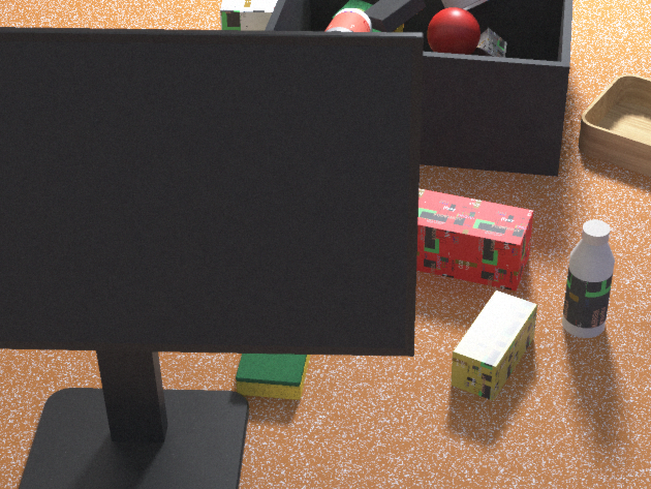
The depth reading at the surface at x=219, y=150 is 111.8cm.
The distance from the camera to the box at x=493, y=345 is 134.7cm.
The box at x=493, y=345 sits 134.7cm from the camera.
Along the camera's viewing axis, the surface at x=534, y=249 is 154.6cm out.
